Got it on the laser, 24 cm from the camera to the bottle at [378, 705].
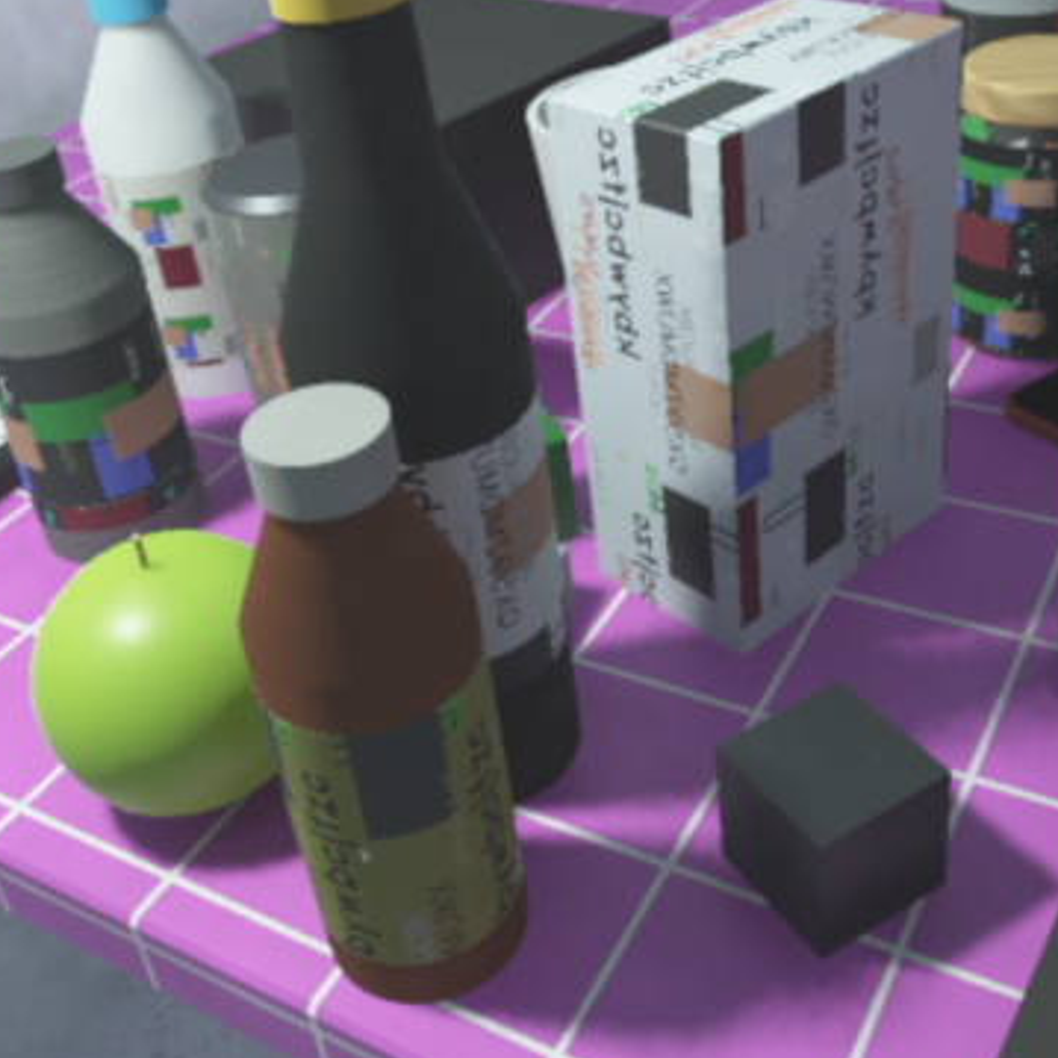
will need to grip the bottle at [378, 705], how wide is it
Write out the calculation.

Distance from the camera ≈ 24.0 cm (given)
Opposite edges: (267, 724), (488, 663)
Apparent span = sqrt((488 - 267)^2 + (724 - 663)^2) = 229 px
Focal length ≈ 1420 px
Real span = distance from the camera * apparent span / focal length = 24.0 * 229 / 1420 = 3.9 cm
